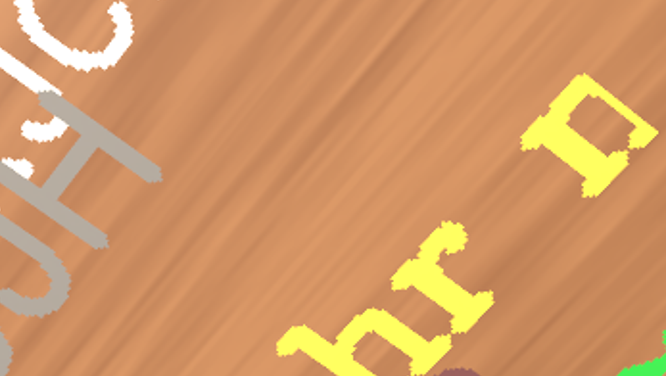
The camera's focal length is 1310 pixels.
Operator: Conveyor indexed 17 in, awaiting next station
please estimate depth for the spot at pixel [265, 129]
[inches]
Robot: about 4.6 in
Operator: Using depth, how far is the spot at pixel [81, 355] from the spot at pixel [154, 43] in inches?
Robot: about 1.3 in
